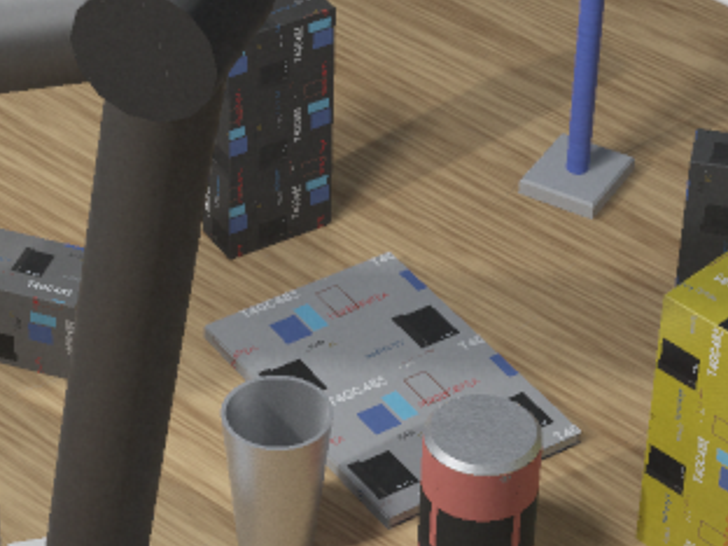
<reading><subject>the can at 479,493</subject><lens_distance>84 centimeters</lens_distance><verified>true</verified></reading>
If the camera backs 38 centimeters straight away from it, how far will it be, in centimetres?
That comes to 122 centimeters.
